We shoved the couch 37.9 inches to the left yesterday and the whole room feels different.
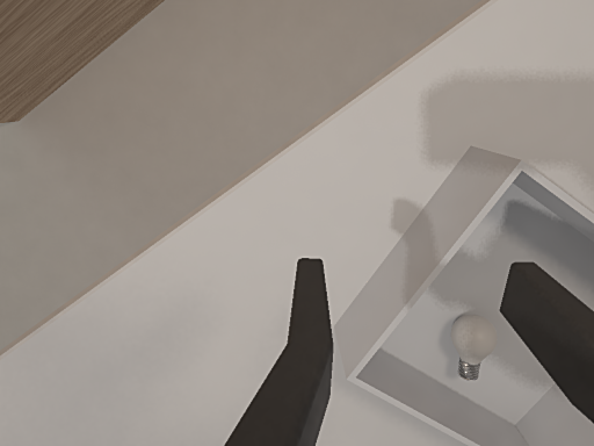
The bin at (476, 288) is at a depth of 9.9 inches.
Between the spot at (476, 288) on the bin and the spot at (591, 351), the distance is 7.3 inches.
